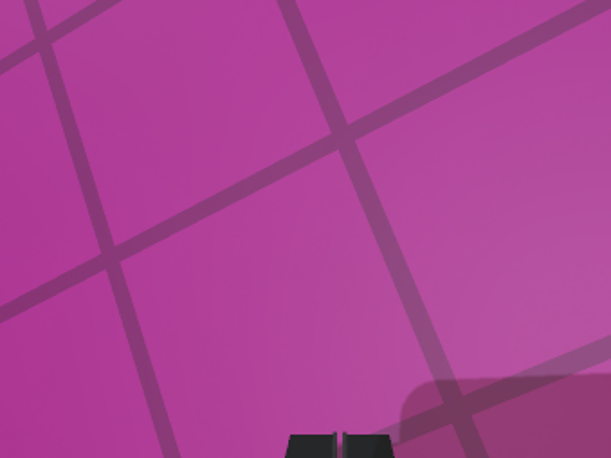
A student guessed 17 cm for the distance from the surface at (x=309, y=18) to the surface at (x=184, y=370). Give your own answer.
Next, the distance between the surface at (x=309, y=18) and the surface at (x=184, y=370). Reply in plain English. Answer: Approximately 7.2 cm.
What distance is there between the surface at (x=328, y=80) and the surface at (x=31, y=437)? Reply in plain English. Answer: That's roughly 9.3 cm.
